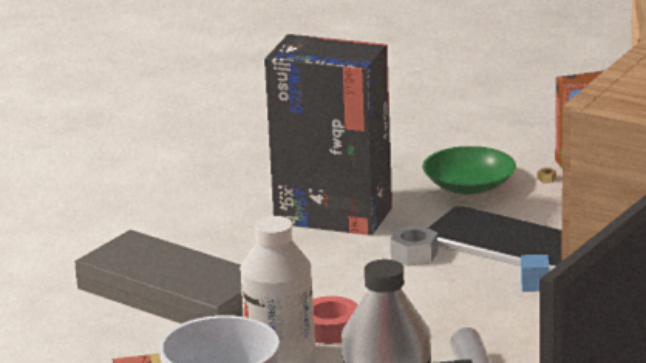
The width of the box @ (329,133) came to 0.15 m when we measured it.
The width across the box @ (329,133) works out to 0.15 m.
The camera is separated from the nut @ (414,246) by 3.03 m.
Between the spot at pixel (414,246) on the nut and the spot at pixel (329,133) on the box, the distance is 0.18 m.
